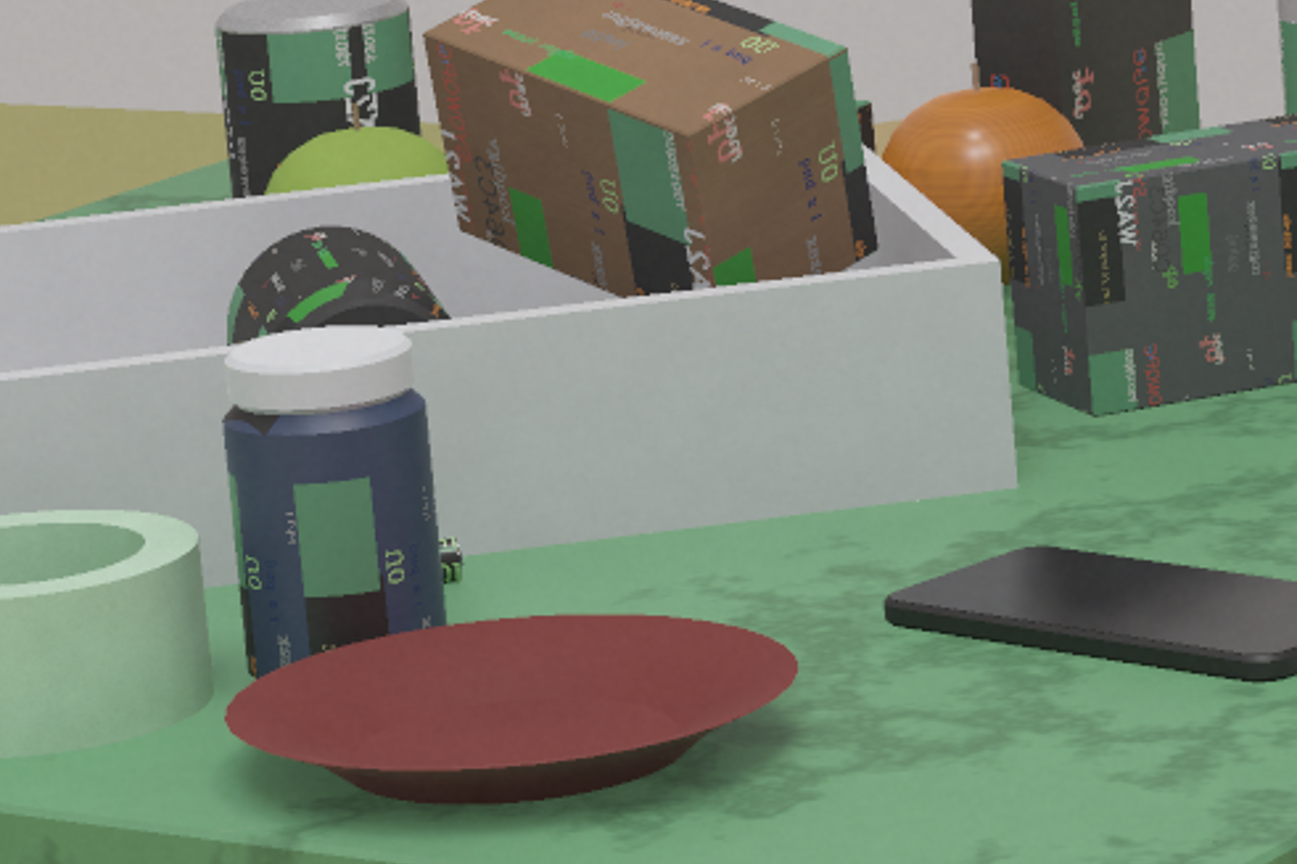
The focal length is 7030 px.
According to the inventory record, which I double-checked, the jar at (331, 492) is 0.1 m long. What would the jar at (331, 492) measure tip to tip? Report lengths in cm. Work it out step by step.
True size ~ 10.0 cm (from the question)
So the length is 10.0 cm.
